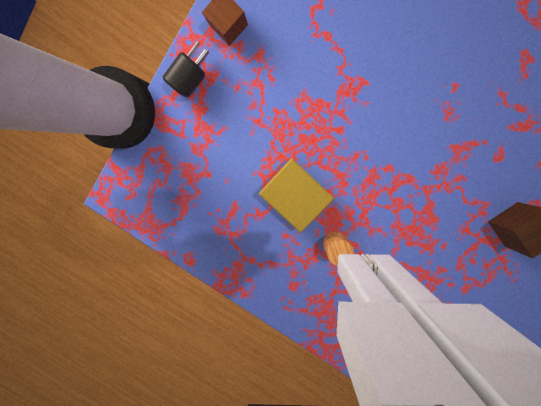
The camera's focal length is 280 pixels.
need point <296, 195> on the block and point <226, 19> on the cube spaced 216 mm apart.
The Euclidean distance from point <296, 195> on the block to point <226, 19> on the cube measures 194 mm.
